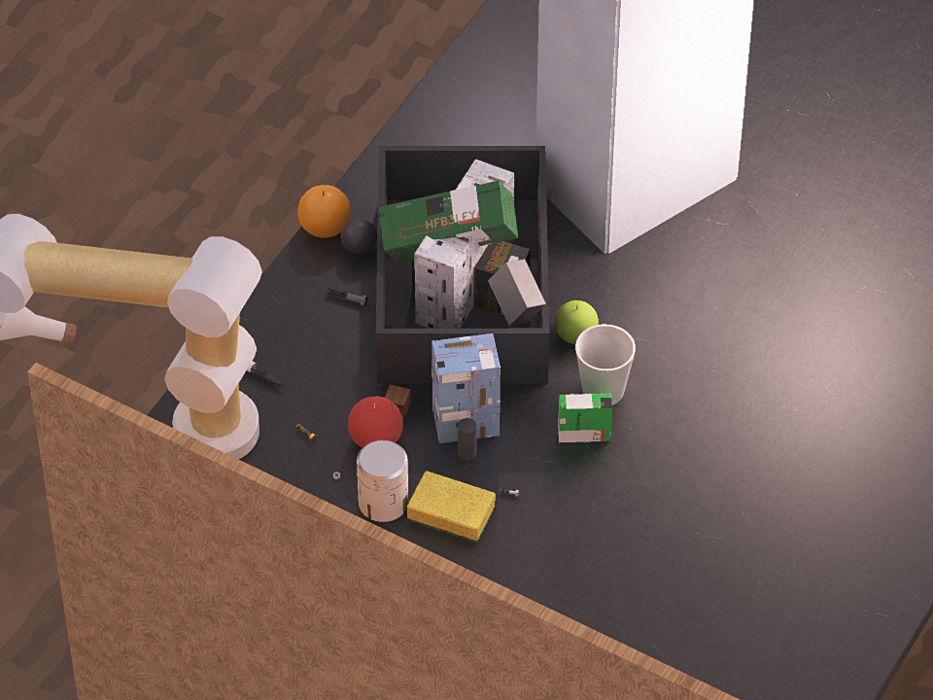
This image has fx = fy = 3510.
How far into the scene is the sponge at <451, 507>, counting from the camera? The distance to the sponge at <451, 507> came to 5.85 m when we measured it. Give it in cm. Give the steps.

Distance = 585.0 cm (as stated)
No estimate is needed, so the answer is 585.0 cm.
